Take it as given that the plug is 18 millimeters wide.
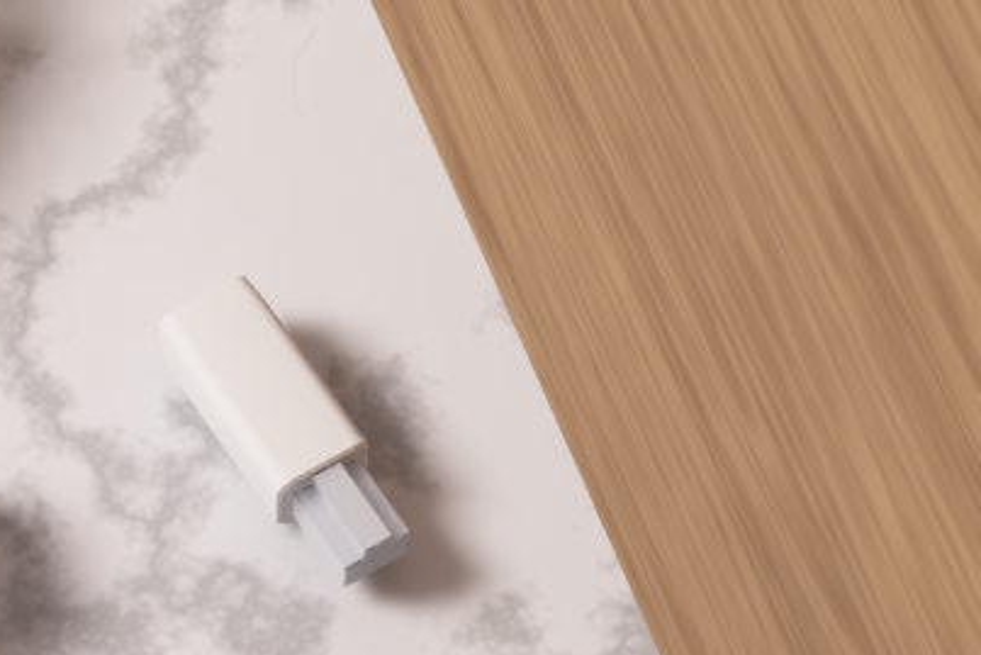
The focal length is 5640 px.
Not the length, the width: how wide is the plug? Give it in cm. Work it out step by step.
True size = 1.8 cm (from the question)
There's nothing to calculate: the width is 1.8 cm.
